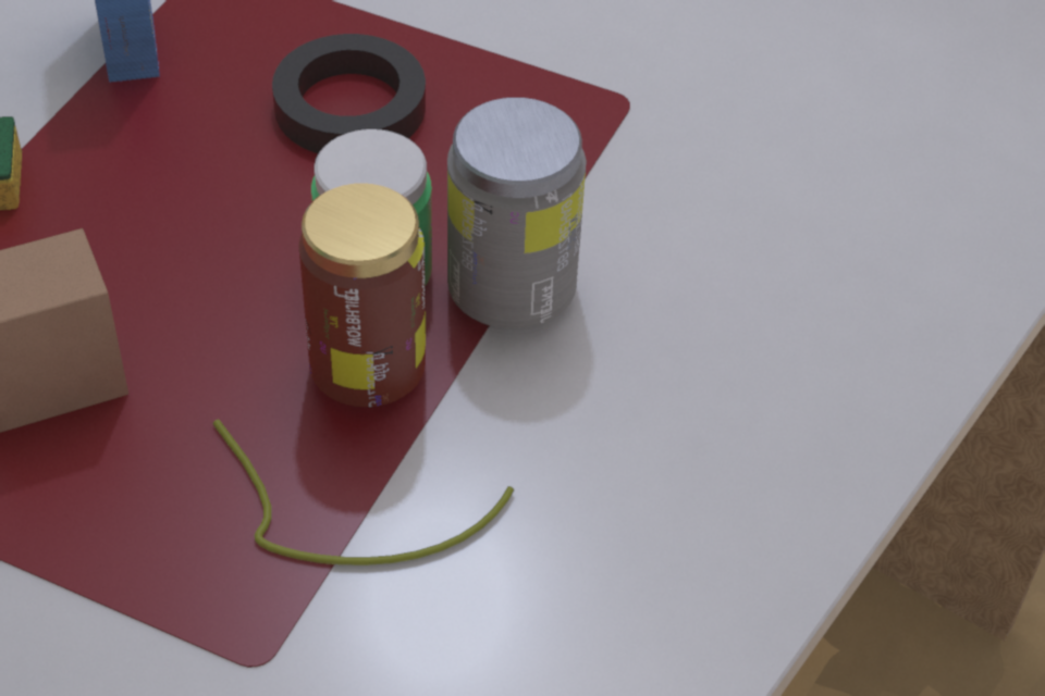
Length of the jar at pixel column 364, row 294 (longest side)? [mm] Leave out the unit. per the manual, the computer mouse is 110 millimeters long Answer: 147
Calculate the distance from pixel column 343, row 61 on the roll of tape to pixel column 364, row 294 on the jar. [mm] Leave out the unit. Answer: 352
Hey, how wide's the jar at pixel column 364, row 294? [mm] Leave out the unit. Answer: 74
